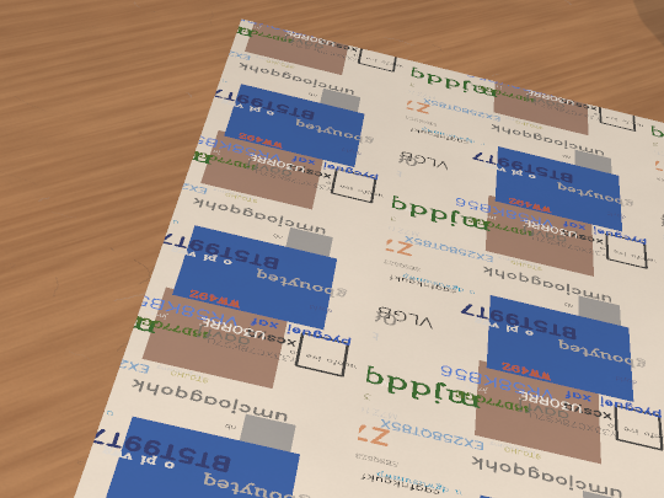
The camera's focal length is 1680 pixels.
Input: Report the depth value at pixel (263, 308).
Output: About 19 inches.
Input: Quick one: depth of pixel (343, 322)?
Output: About 19.1 inches.
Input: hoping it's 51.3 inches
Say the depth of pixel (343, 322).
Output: About 19.1 inches.
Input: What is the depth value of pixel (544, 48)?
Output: About 26 inches.
